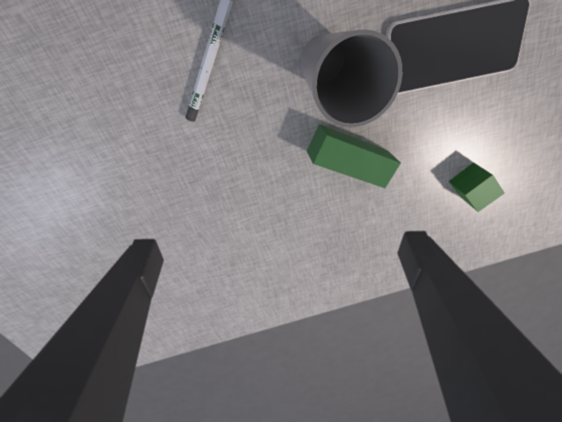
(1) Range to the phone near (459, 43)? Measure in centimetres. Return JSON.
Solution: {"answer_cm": 32.6}
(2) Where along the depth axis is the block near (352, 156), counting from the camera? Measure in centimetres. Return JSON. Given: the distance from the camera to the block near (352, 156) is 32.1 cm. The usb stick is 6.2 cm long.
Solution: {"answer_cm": 32.1}
